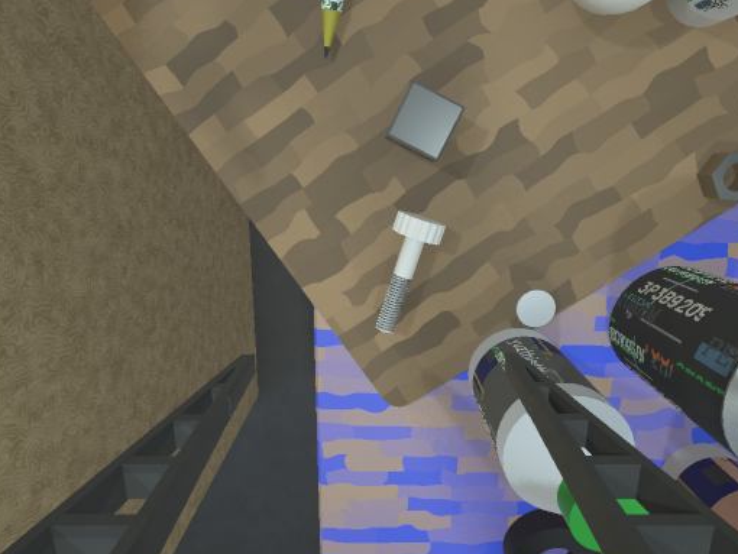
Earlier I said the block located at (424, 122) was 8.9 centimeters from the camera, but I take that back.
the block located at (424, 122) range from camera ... 24.2 centimeters.
